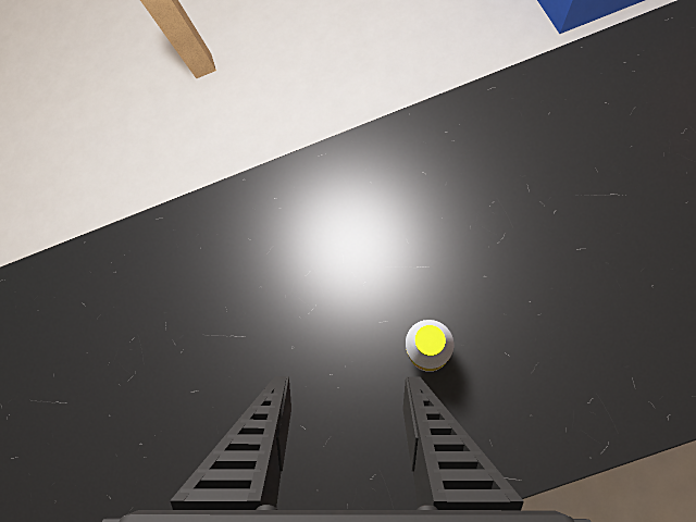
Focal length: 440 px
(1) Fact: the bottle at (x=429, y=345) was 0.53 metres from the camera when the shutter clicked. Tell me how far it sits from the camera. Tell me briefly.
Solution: From what you told me, 0.53 metres.
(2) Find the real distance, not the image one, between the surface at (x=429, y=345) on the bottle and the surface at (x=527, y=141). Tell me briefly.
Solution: Straight line: 0.42 metres.
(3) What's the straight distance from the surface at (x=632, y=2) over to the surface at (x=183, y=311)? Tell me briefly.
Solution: Straight line: 2.04 metres.
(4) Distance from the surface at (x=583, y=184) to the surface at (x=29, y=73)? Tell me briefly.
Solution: I get 2.6 metres.
